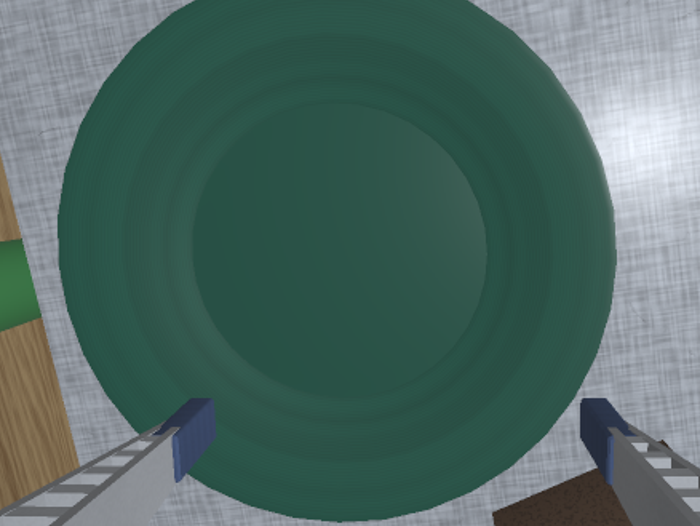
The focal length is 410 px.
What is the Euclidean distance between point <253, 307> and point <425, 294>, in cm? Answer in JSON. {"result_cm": 8.1}
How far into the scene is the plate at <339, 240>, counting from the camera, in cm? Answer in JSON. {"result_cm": 19}
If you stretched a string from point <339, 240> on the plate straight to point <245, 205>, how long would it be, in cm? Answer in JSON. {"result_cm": 4.6}
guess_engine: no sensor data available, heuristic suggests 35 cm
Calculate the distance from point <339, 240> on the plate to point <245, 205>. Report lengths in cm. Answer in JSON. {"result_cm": 4.6}
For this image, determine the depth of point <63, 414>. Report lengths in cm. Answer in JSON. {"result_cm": 111.8}
